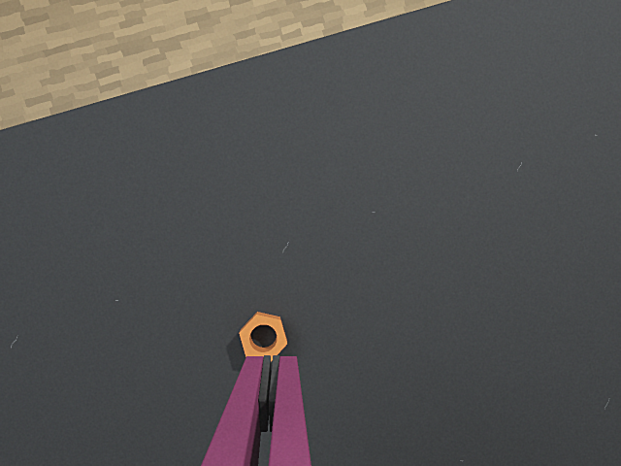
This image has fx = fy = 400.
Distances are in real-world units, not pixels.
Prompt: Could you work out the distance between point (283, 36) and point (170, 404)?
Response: 110.2 centimetres.

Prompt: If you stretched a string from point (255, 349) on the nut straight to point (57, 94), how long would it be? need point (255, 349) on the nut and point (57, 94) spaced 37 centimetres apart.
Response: 112.5 centimetres.

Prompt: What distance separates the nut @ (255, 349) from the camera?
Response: 24.1 centimetres.

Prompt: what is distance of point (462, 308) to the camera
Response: 26.5 centimetres.

